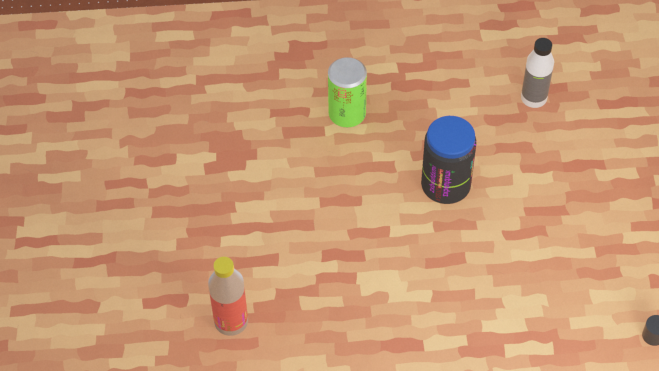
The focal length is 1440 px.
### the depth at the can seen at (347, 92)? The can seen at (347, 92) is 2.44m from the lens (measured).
The depth of the can seen at (347, 92) is 2.44m.

